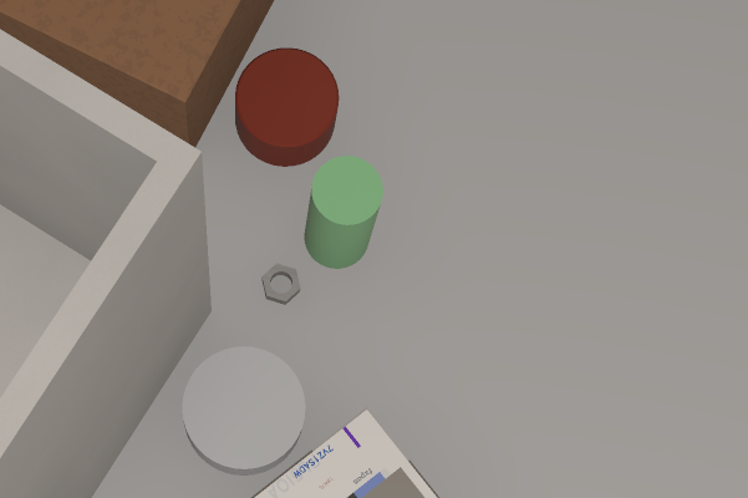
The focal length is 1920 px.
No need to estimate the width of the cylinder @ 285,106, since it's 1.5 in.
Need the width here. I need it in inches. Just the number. 1.5
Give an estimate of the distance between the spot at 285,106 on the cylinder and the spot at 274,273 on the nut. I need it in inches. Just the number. 2.5
